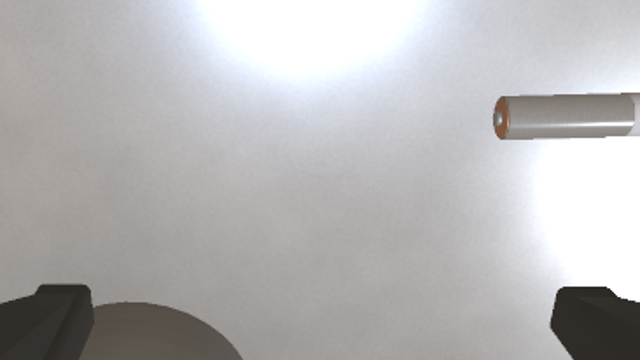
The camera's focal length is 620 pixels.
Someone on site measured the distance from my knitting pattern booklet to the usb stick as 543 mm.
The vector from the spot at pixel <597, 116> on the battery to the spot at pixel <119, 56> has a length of 113 mm.
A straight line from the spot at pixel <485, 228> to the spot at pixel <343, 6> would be 71 mm long.
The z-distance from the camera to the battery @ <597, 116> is 153 mm.
